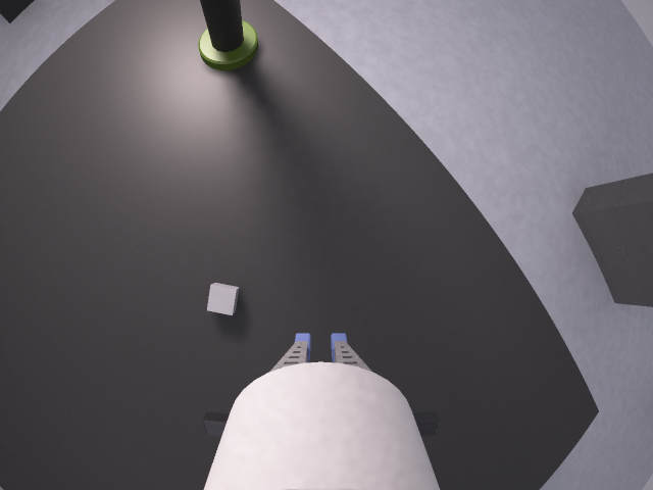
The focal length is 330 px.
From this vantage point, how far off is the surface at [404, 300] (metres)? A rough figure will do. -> Roughly 0.44 meters.
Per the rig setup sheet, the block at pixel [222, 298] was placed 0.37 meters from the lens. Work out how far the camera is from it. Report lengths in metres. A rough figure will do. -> 0.37 meters, going by the figure you gave.
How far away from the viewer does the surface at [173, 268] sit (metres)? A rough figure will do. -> Depth: 0.39 meters.
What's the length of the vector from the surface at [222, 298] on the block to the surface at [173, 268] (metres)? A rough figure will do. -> 0.08 meters
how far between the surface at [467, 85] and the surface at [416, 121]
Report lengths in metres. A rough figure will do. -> I get 0.37 meters.
